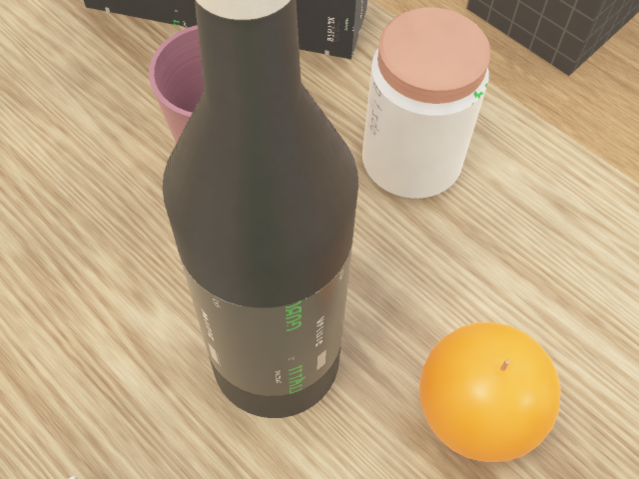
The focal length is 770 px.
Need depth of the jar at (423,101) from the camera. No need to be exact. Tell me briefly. About 43 cm from the camera.
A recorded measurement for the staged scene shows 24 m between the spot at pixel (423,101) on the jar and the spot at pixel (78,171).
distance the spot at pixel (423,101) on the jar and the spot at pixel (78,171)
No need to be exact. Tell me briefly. 24 m can't be right. It looks like about 24 cm.
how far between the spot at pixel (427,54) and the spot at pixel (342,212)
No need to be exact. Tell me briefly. About 18 cm apart.
